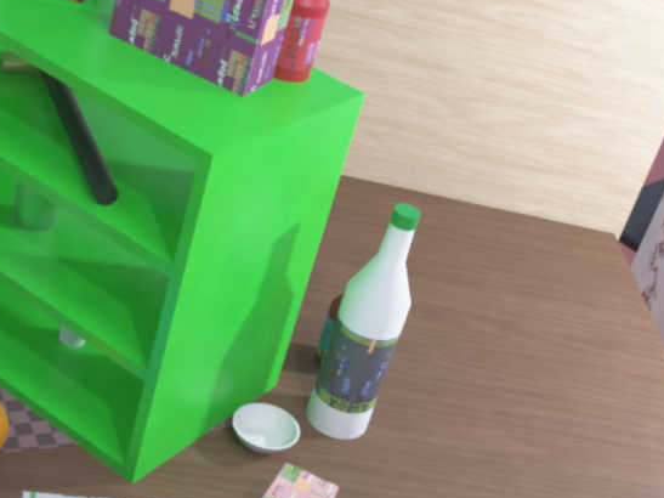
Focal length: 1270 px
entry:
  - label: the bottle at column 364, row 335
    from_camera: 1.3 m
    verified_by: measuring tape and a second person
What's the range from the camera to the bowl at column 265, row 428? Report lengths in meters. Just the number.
1.34
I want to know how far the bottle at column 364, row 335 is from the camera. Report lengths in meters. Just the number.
1.3
